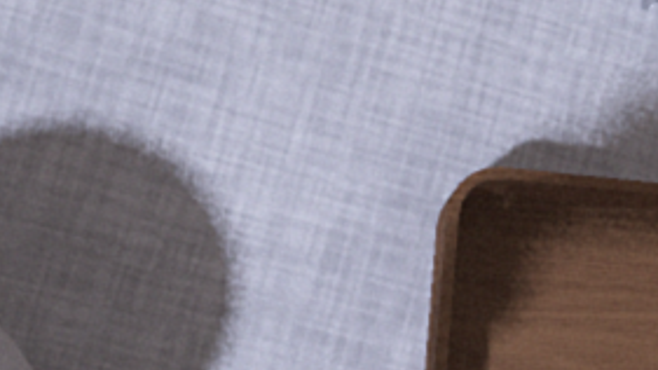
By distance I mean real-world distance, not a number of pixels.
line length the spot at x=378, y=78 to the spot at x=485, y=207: 4.5 centimetres.
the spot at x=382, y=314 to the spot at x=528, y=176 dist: 5.5 centimetres.
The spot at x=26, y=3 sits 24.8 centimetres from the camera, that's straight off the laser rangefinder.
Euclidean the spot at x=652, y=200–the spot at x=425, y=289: 6.1 centimetres.
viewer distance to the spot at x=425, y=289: 23.4 centimetres.
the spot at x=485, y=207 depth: 23.4 centimetres.
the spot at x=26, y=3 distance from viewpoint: 24.8 centimetres.
